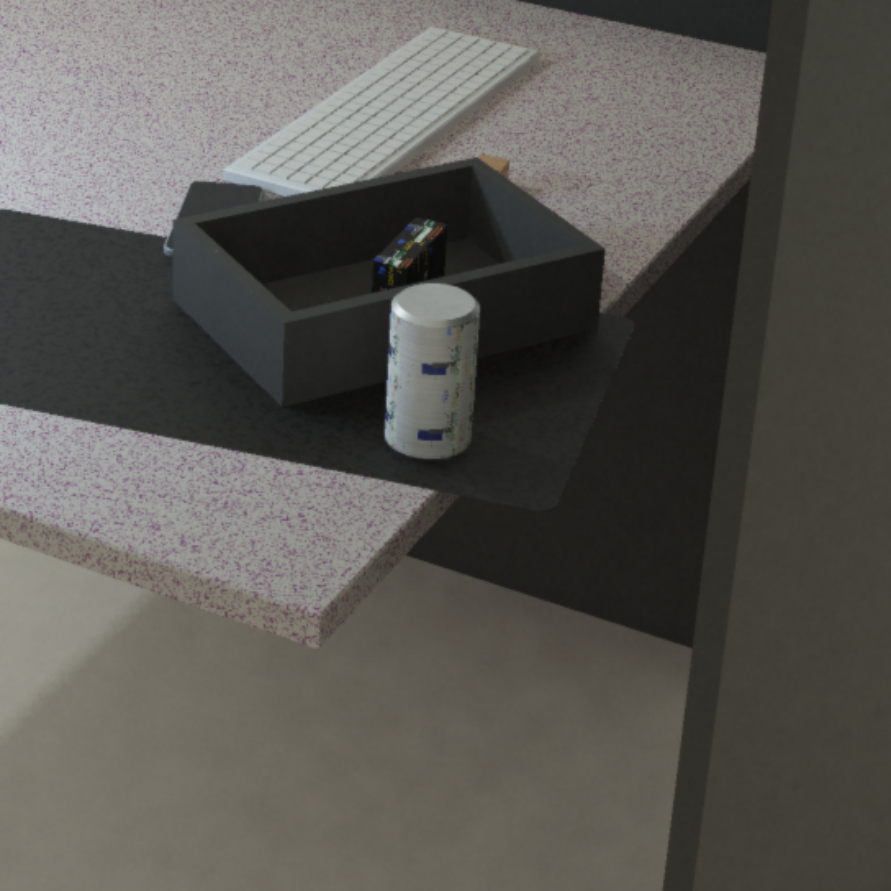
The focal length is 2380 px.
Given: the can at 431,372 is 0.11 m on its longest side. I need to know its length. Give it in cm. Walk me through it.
Real size = 11.0 cm (your figure)
So the length is 11.0 cm.
